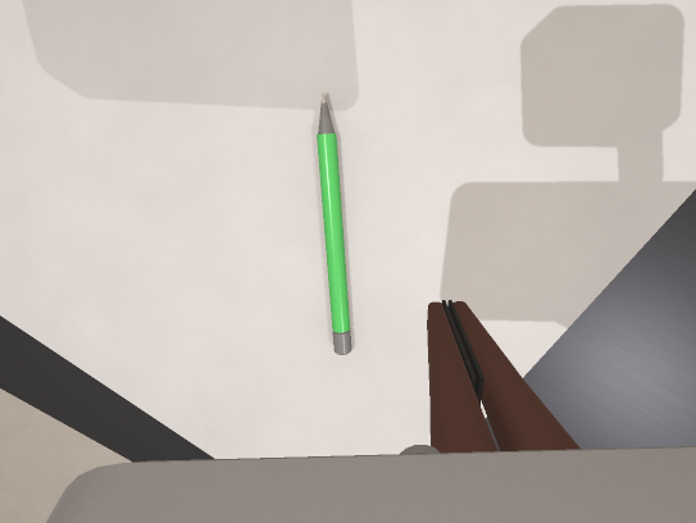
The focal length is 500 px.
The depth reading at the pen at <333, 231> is 22.5cm.
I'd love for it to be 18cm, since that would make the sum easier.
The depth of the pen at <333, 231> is 22.5cm.
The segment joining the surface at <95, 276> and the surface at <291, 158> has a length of 12cm.
